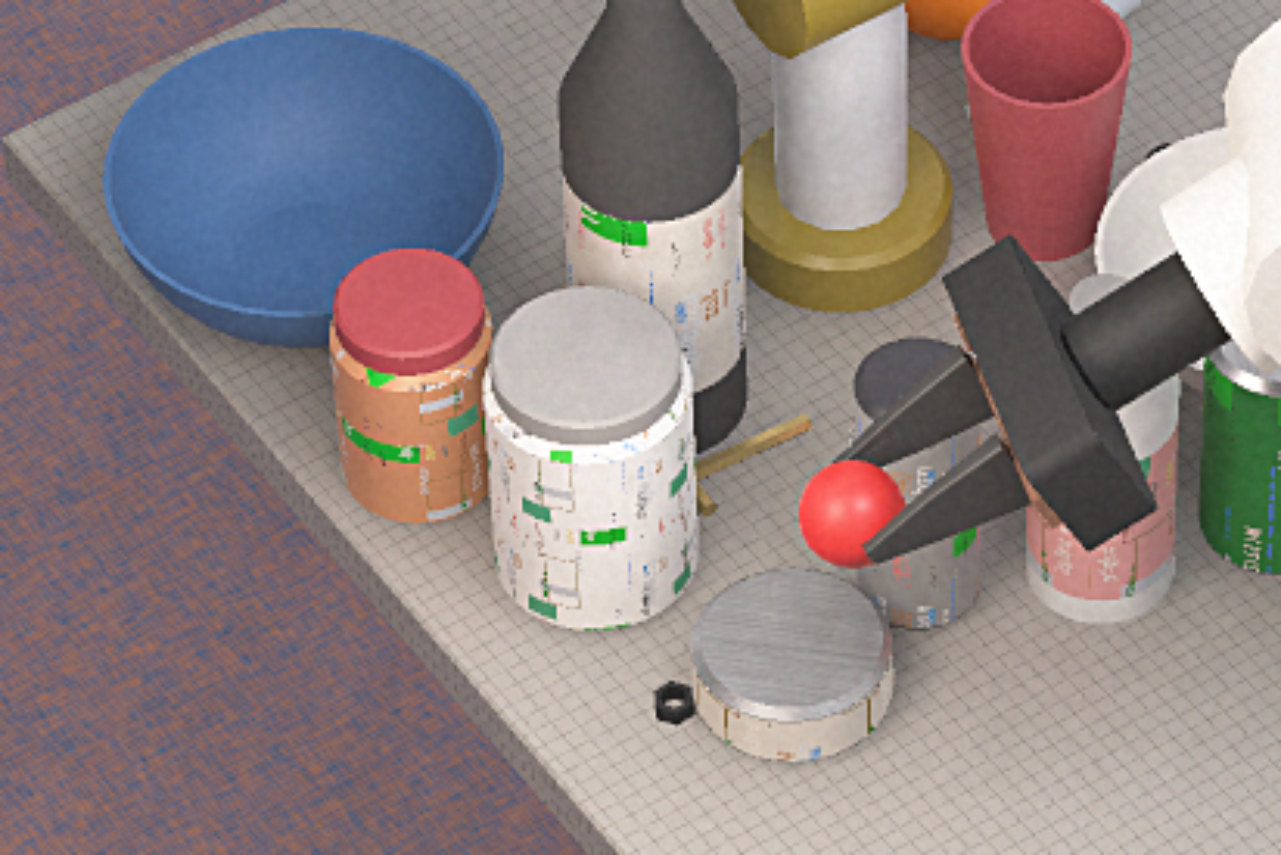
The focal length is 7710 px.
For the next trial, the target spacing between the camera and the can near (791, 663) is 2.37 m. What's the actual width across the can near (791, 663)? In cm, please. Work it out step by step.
Depth ≈ 323.6 cm
Edge pixels: (691, 665), (890, 665)
Apparent size = 890 - 691 = 199 px
Real size = depth × apparent size / focal length = 323.6 × 199 / 7710 = 8.4 cm
